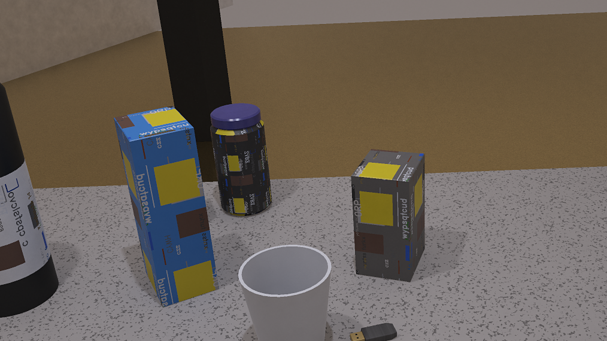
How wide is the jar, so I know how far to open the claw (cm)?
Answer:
6.7 centimeters.
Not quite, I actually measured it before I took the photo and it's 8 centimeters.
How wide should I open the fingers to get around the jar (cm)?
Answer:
8 centimeters.
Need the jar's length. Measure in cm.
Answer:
17.6 centimeters.
